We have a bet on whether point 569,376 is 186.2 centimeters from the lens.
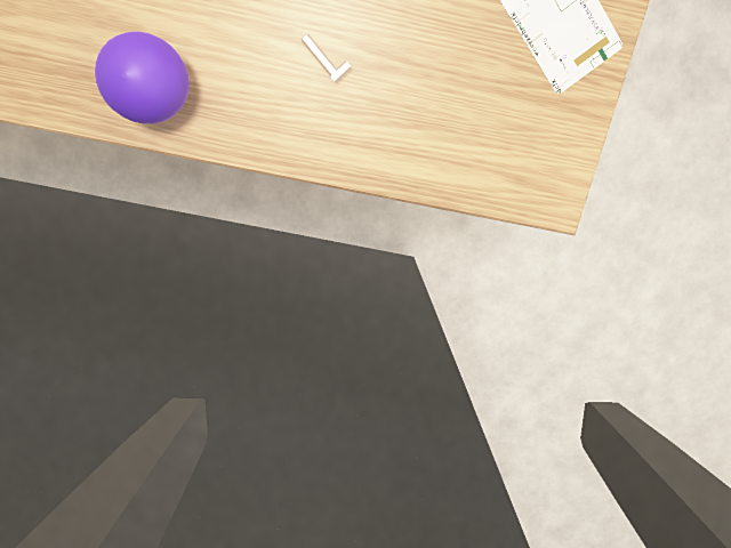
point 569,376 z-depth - 137.7 centimeters.
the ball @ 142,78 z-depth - 31.4 centimeters.
